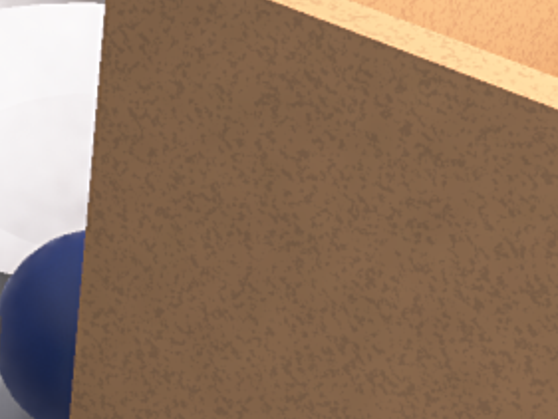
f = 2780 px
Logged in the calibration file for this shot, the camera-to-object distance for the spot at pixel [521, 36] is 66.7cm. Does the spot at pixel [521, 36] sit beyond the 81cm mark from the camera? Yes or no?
no
